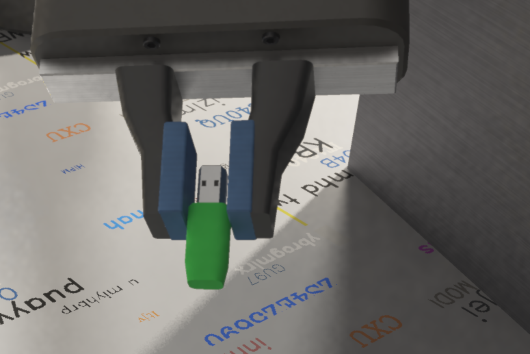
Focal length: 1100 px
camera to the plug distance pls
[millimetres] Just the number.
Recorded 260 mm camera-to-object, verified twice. 260
